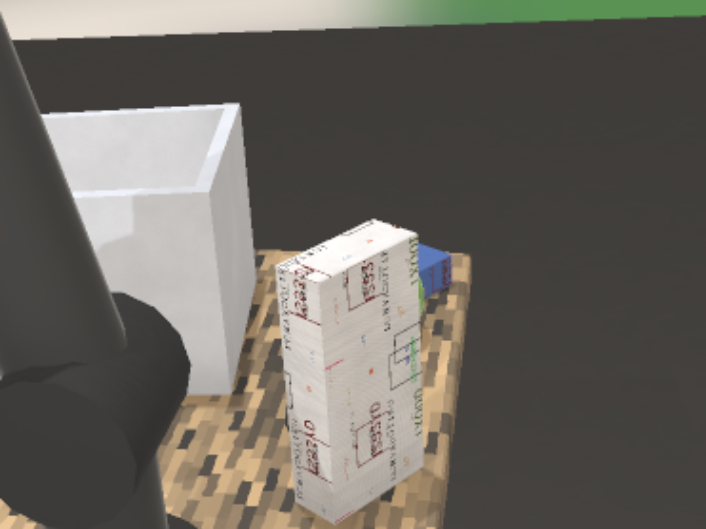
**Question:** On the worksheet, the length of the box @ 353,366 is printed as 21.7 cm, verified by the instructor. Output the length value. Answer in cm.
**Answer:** 21.7 cm

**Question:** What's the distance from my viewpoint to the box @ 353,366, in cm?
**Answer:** 88.4 cm

